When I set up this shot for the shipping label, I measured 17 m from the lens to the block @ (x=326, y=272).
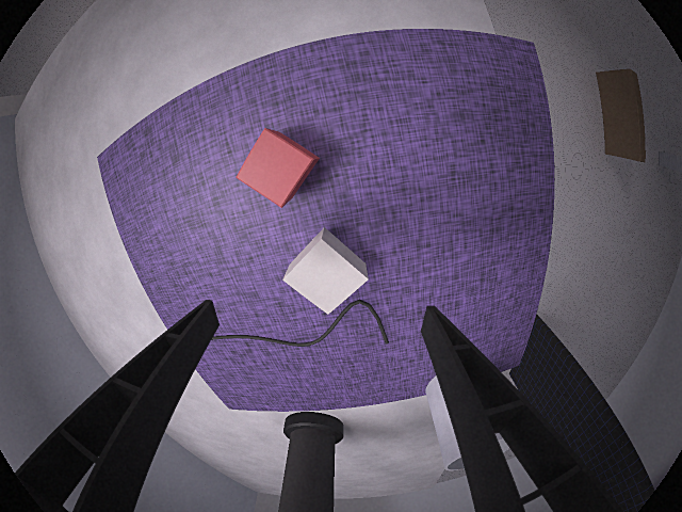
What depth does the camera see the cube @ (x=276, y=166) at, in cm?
13.1 cm

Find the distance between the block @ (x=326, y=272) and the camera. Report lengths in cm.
About 16.8 cm, going by the photo. Is 17 m a typo?

